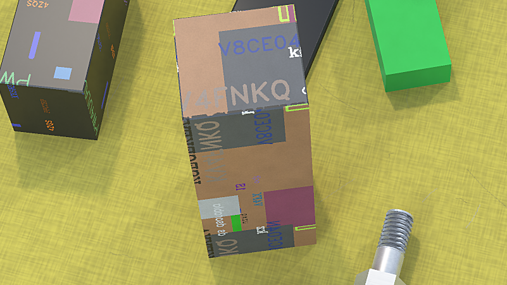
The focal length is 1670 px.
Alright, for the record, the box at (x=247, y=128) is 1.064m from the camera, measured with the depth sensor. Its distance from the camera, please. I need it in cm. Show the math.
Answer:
Distance from the camera = 106.4 cm (given)
There's nothing to calculate: the depth is 106.4 cm.
